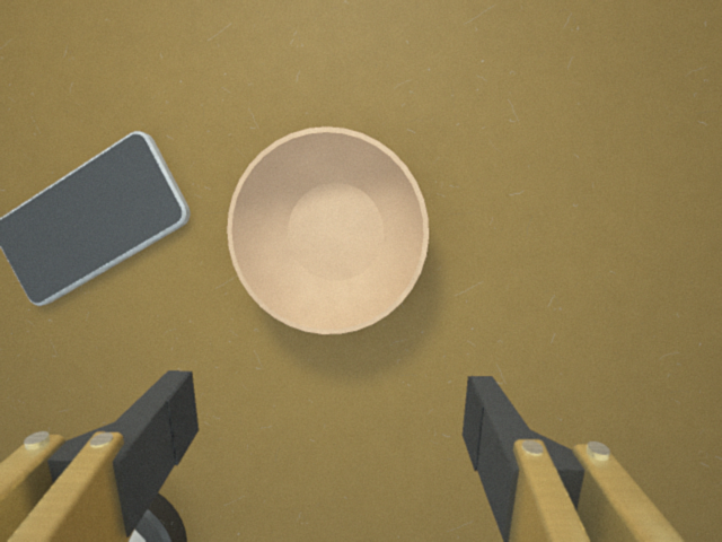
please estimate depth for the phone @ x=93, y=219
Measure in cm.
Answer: 29.8
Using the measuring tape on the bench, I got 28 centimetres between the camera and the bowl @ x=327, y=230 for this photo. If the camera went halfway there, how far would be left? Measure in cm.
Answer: 14
